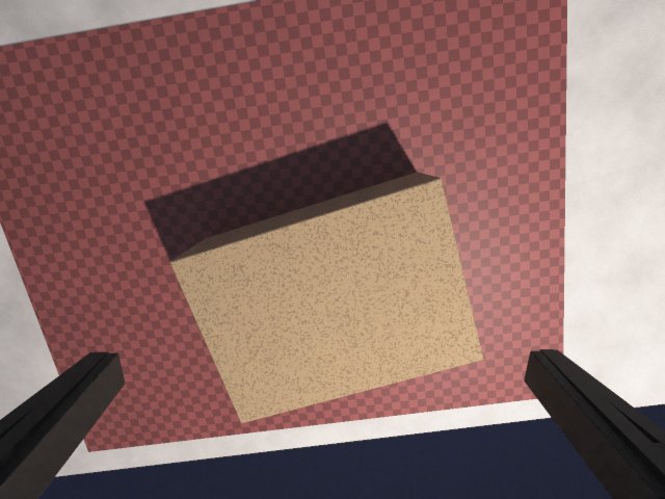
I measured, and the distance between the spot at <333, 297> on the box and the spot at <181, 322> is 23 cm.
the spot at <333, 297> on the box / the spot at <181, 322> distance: 23 cm
